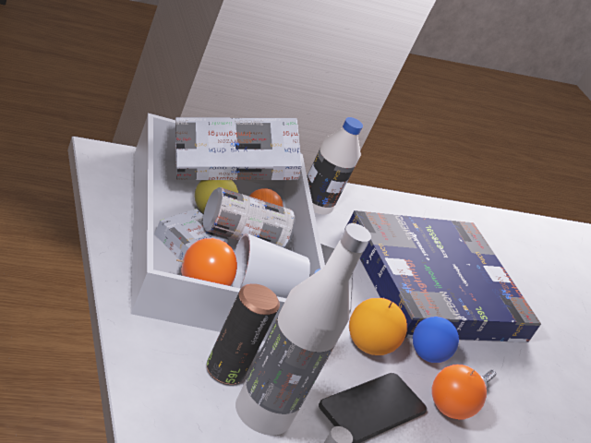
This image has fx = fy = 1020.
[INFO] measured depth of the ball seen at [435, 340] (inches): 57
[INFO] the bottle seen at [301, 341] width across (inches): 3
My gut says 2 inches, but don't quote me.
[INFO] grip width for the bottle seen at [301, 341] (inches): 3
